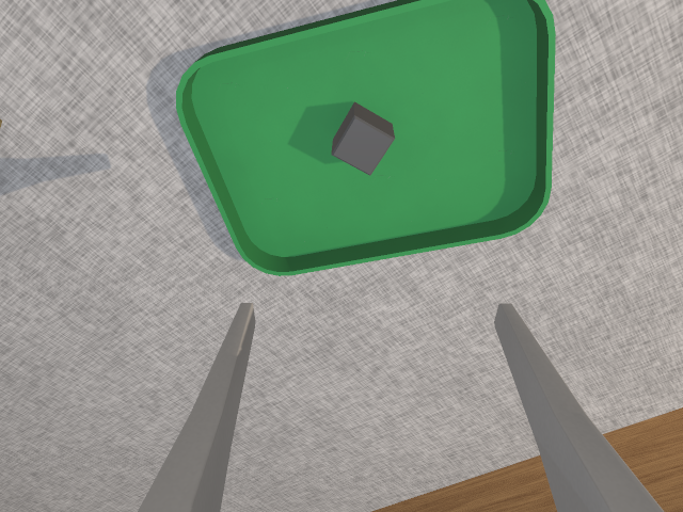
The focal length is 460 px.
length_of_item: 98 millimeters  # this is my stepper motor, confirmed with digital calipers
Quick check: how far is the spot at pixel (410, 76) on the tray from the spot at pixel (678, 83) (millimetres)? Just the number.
141

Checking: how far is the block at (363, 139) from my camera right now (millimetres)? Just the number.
234

